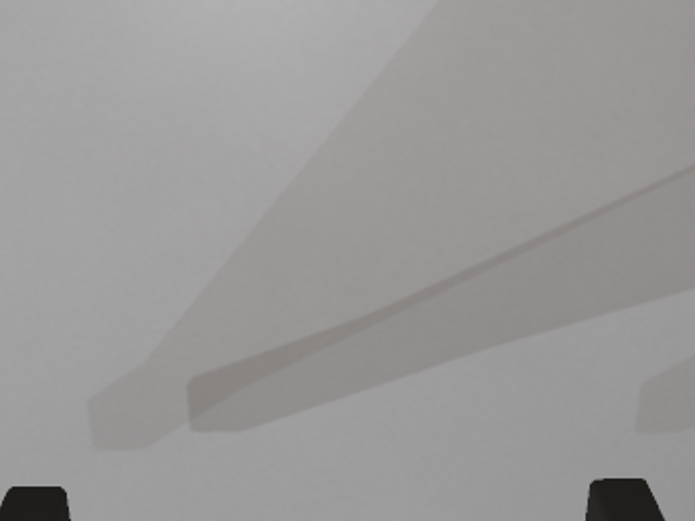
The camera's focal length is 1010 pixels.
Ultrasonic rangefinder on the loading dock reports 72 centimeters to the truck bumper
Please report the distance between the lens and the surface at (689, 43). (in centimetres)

10.1

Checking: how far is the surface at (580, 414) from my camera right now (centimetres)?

11.7

